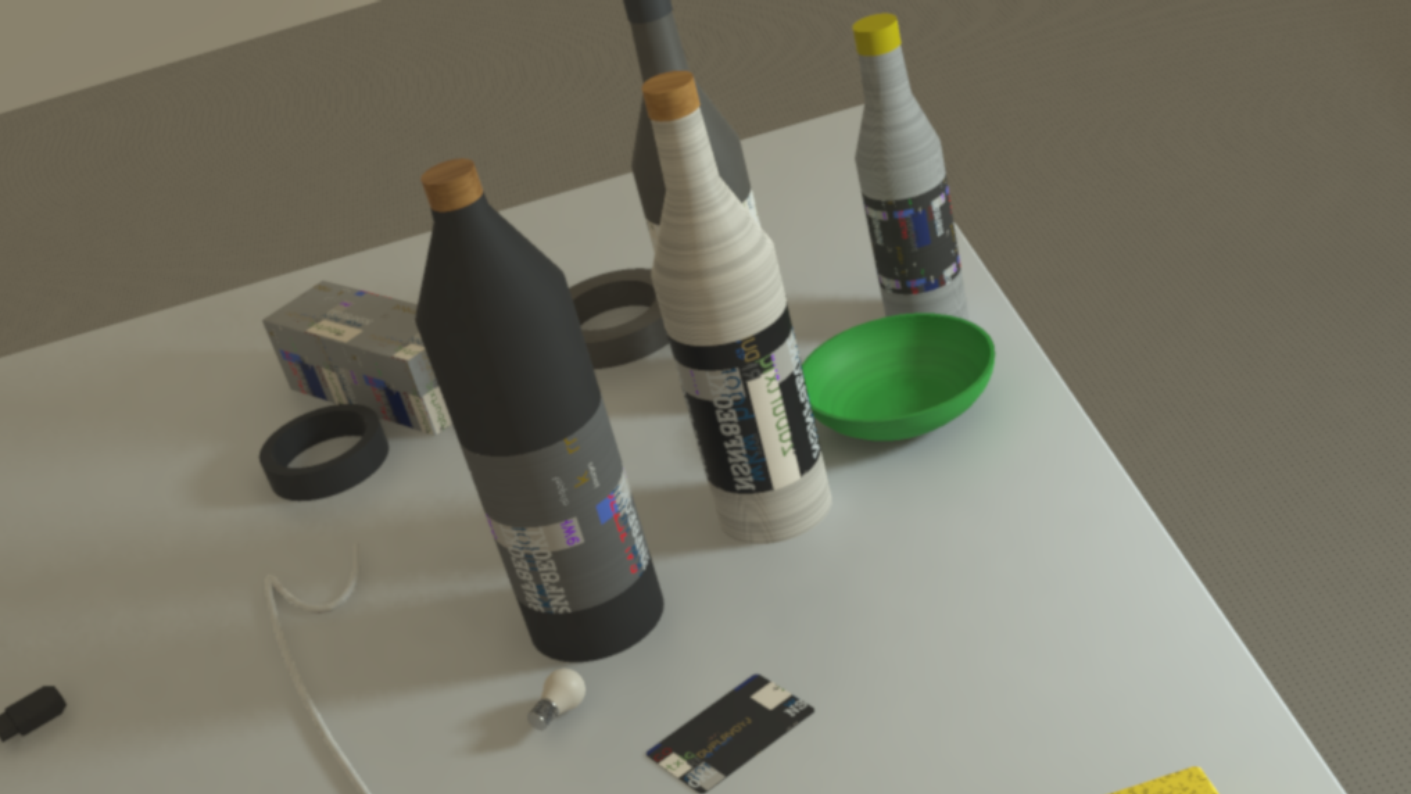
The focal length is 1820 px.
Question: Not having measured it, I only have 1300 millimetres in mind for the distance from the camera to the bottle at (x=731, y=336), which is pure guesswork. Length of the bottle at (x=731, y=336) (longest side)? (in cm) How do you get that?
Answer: Distance from the camera ≈ 109.7 cm
Edge pixels: (665, 72), (782, 540)
Size in pixels = √((782 − 665)² + (540 − 72)²) = 482 px
Actual size = distance from the camera × size in pixels ÷ focal length = 109.7 × 482 ÷ 1820 = 29.1 cm
